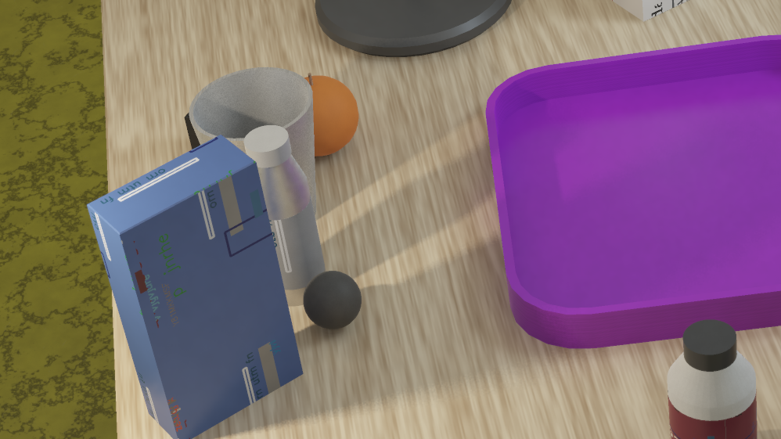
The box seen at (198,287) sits 121 centimetres from the camera.
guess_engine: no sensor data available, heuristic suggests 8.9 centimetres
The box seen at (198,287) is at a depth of 121 centimetres.
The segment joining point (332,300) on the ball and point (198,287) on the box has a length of 12.7 centimetres.
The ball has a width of 3.9 centimetres.
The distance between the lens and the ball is 130.3 centimetres.
